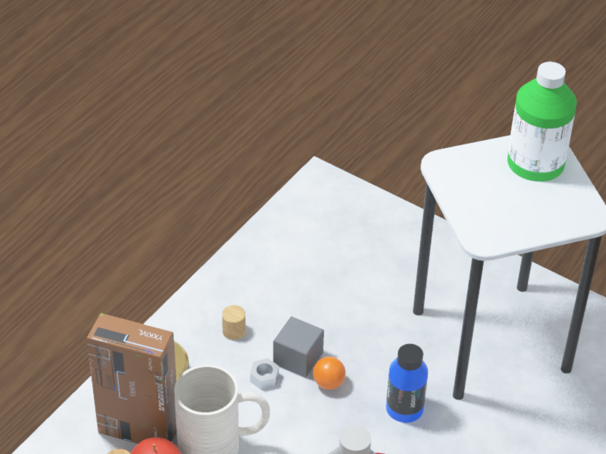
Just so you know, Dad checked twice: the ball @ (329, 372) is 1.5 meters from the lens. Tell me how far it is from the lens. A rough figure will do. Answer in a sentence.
The distance from the camera to the ball @ (329, 372) is 1.5 meters.
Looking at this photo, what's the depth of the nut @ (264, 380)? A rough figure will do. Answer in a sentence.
The camera is separated from the nut @ (264, 380) by 1.5 meters.
